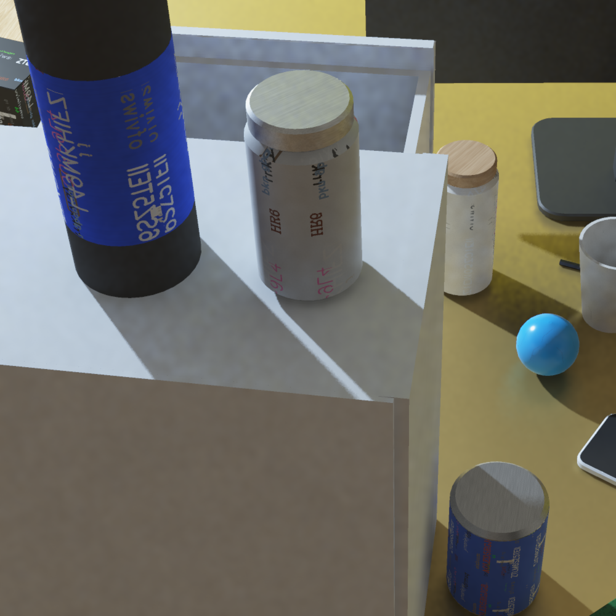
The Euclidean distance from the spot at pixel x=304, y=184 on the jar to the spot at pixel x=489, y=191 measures 553 mm.
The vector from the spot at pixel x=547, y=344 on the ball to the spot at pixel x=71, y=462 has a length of 538 mm.
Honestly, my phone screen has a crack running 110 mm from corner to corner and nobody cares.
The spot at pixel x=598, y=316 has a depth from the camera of 1251 mm.
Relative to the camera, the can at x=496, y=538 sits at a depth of 971 mm.
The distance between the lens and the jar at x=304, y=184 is 694 mm.
